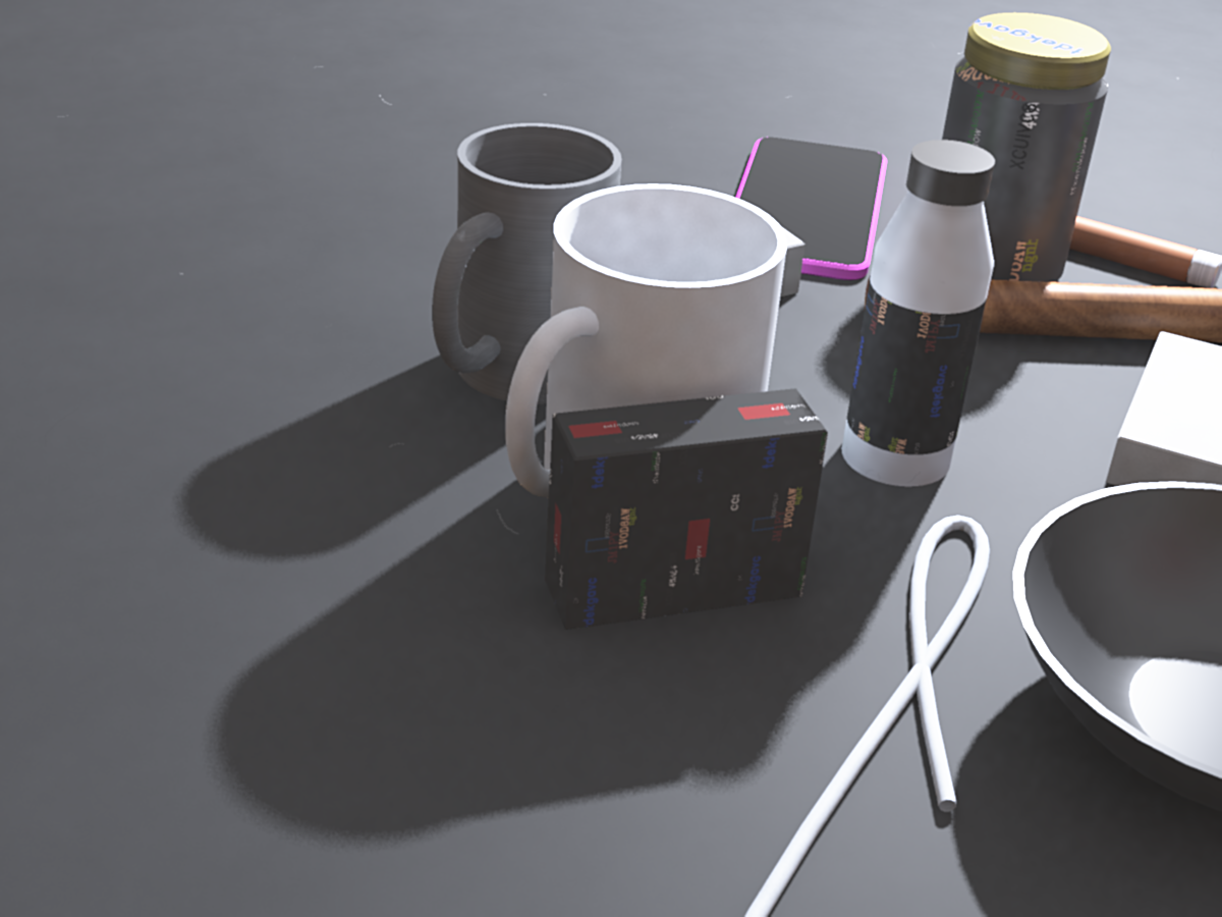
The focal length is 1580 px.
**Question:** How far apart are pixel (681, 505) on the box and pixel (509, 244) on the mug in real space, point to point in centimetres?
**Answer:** 15.4 centimeters

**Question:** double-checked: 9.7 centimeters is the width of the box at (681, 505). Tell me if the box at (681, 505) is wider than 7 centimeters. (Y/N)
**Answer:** Y

